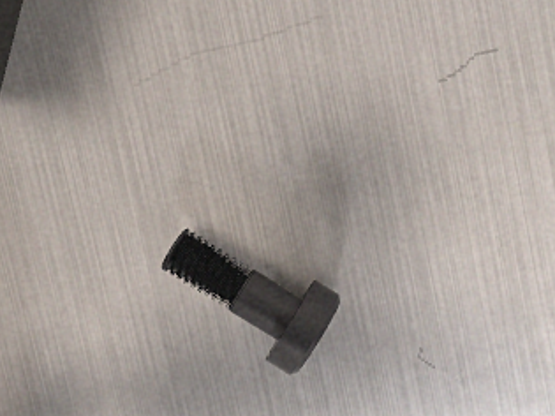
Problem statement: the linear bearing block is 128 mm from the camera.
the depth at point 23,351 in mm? About 143 mm.
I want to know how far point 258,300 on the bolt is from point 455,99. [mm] About 46 mm.
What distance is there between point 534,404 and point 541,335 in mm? About 12 mm.
